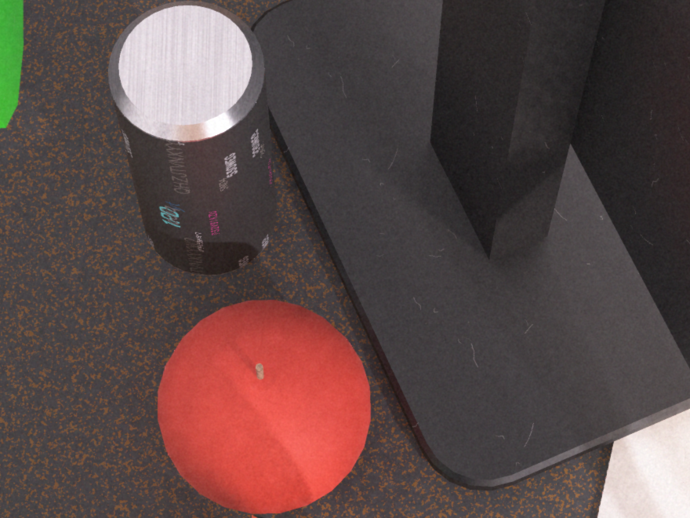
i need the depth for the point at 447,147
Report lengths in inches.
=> around 30.4 in
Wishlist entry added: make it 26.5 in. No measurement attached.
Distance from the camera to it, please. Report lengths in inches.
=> around 30.4 in
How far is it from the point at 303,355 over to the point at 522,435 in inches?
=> around 3.9 in
